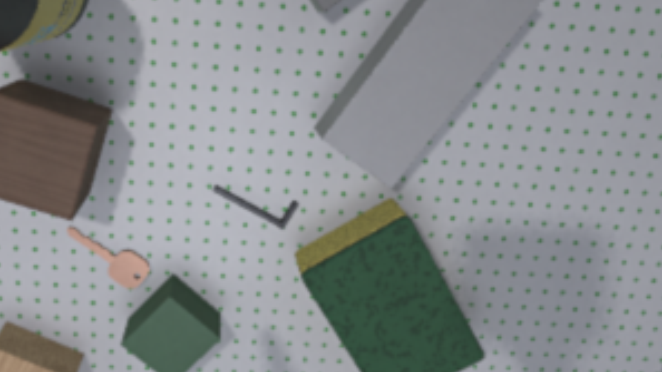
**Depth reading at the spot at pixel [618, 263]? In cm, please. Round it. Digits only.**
43

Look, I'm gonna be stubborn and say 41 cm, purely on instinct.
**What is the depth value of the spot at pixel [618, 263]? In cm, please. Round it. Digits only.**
43

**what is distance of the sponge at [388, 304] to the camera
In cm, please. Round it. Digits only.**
37

